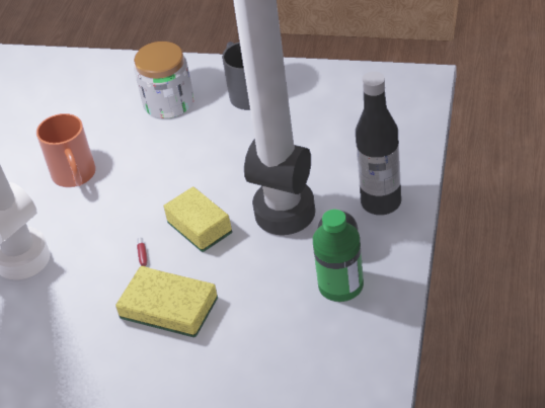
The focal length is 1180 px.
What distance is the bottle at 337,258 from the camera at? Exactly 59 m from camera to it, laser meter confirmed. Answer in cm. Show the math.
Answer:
59 m can't be right, so I'll go by the picture.
Physical size ≈ 6.1 cm
Endpoints: (314, 257), (361, 253)
Size in pixels = √((361 − 314)² + (257 − 253)²) = 47 px
Depth = focal length × physical size ÷ size in pixels = 1180 × 6.1 ÷ 47 = 153.1 cm
